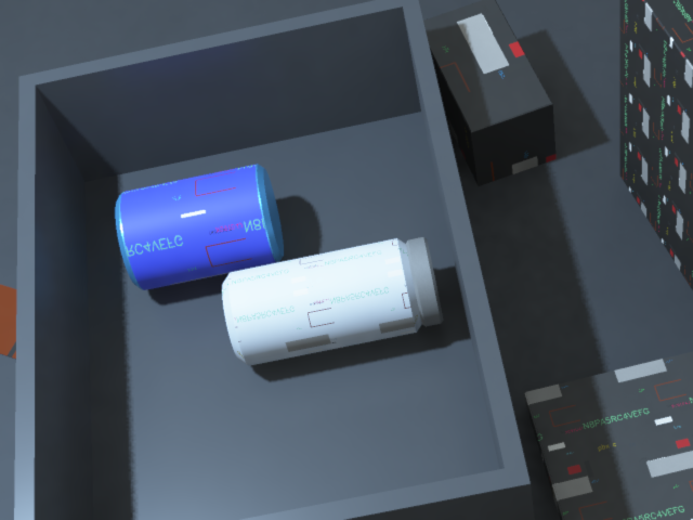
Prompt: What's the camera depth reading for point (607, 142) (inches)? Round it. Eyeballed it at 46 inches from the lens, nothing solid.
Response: 41

